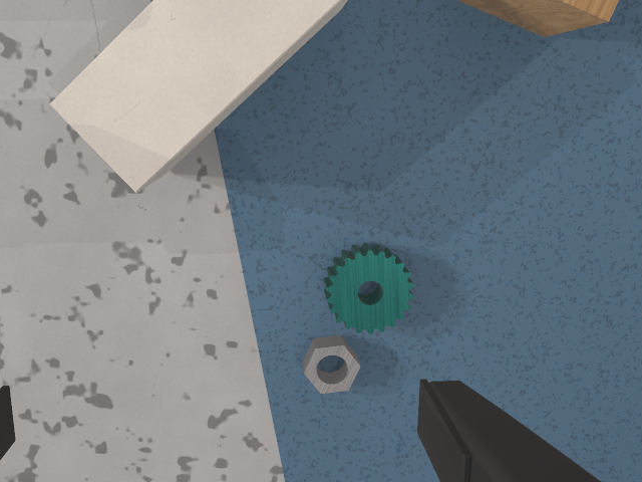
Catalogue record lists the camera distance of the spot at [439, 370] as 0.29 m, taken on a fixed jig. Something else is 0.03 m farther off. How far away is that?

0.32 m.

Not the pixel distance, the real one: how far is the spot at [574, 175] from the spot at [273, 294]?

0.15 m.

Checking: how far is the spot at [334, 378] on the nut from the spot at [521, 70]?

0.16 m.

